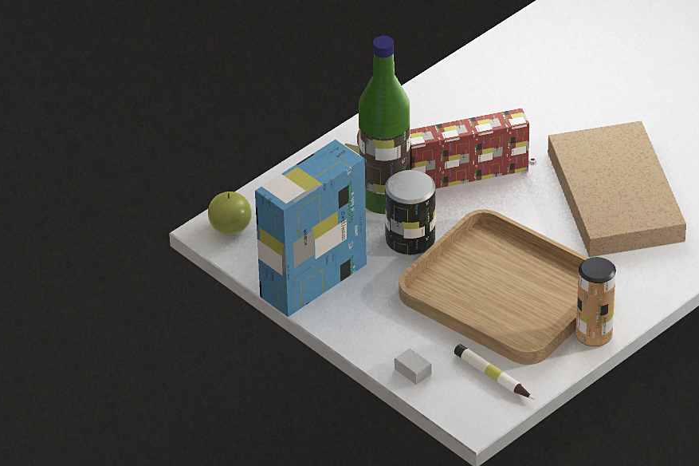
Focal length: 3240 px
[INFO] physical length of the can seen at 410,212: 0.13 meters
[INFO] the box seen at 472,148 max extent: 0.19 meters
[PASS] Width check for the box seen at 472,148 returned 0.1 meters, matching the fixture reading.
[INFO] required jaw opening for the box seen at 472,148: 0.1 meters
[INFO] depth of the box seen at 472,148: 4.85 meters
